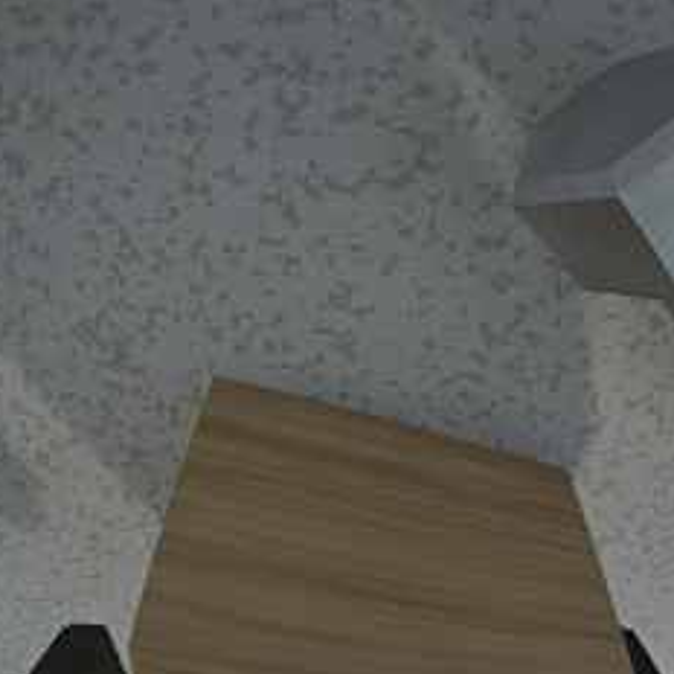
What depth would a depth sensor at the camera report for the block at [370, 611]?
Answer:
5.1 centimetres.
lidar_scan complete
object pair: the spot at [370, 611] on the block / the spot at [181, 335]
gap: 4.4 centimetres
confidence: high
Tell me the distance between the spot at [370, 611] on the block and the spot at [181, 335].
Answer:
4.4 centimetres.
